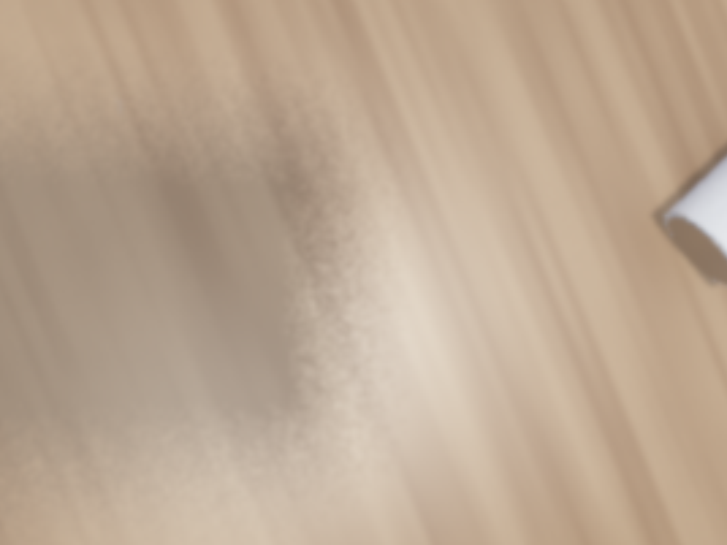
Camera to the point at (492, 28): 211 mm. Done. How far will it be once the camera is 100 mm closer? 111 mm
